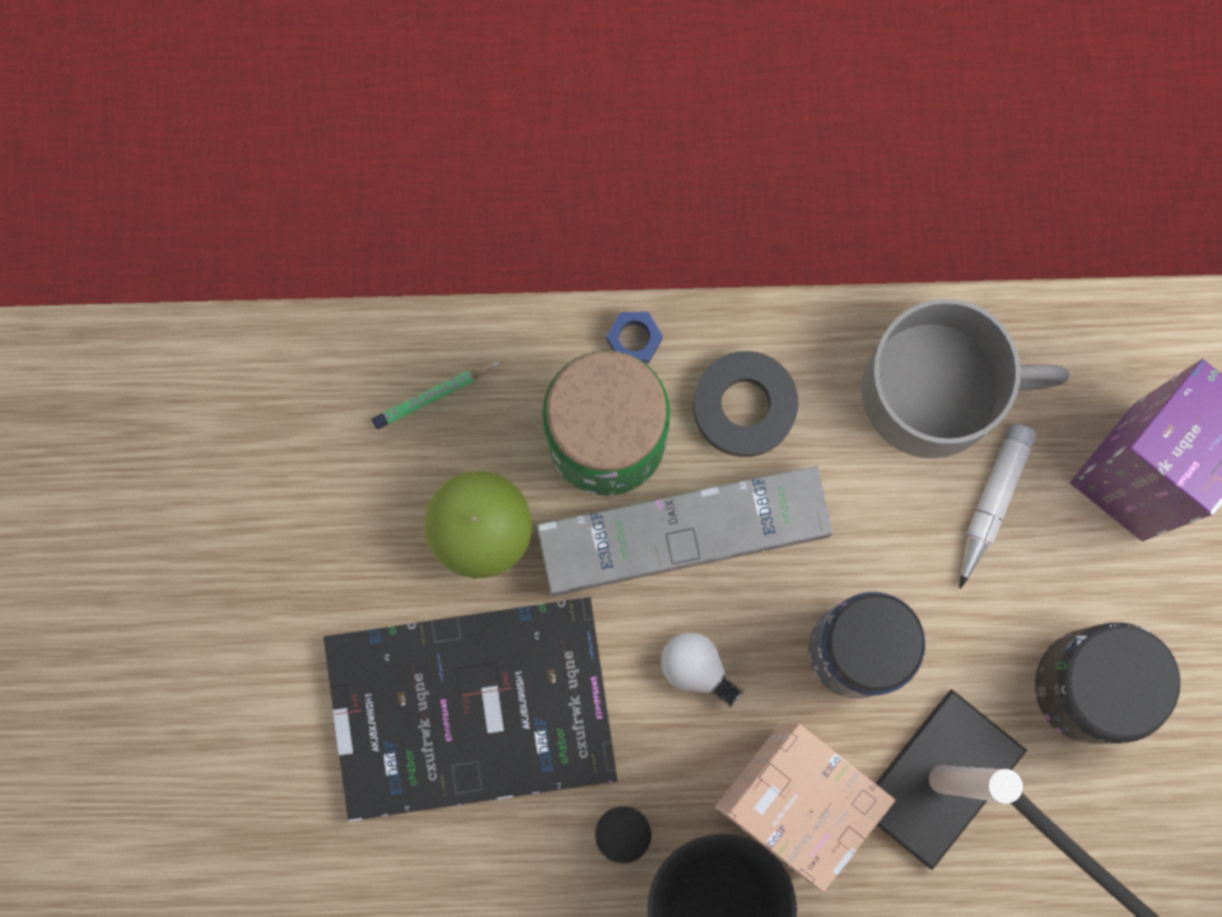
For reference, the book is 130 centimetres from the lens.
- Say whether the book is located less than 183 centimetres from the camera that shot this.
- yes
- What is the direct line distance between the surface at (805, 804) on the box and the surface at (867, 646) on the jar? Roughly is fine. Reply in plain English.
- 9 centimetres
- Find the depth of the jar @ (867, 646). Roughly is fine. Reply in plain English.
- The camera is 121 centimetres from the jar @ (867, 646).
